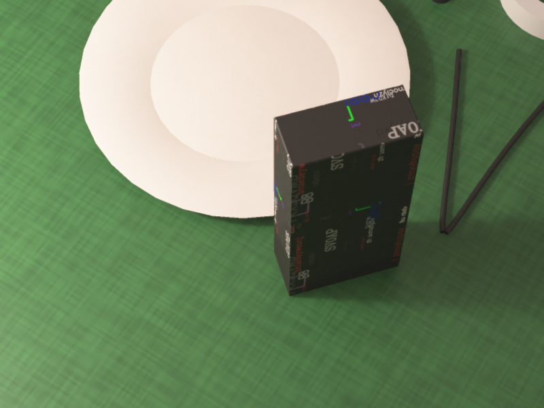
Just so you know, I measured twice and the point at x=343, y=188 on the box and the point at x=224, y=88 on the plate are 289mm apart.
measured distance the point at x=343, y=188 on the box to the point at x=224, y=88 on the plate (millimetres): 289
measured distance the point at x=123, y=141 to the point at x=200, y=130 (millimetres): 76
